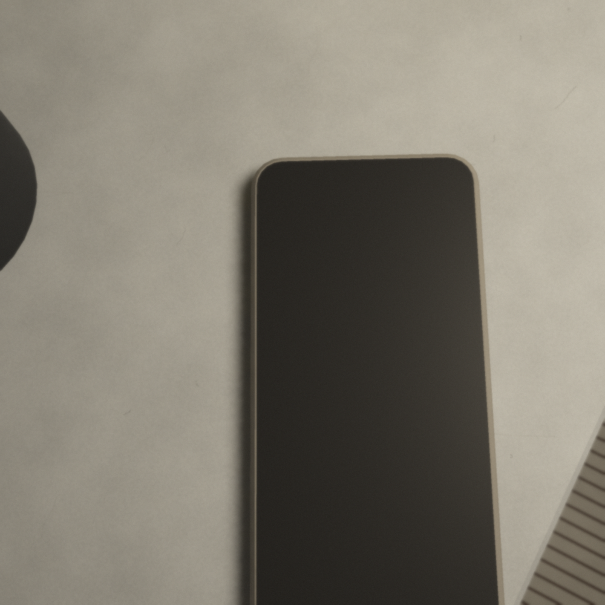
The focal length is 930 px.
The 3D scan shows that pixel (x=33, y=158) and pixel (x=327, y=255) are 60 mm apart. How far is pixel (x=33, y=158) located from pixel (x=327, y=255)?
60 mm
